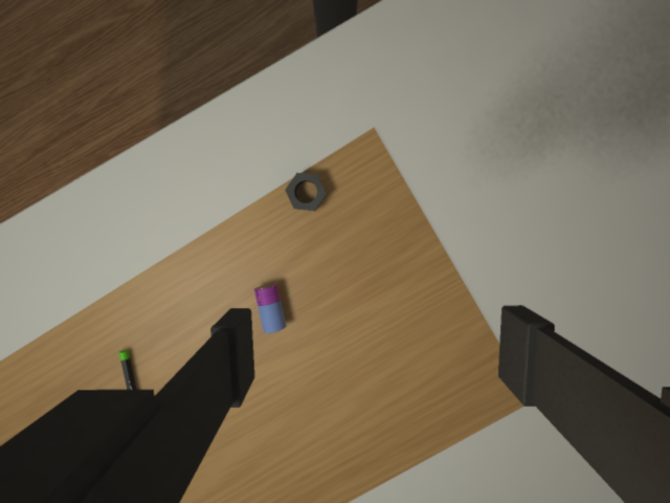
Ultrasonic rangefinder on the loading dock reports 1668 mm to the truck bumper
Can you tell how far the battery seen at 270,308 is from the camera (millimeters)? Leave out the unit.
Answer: 393
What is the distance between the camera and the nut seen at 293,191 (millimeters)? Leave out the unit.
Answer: 384
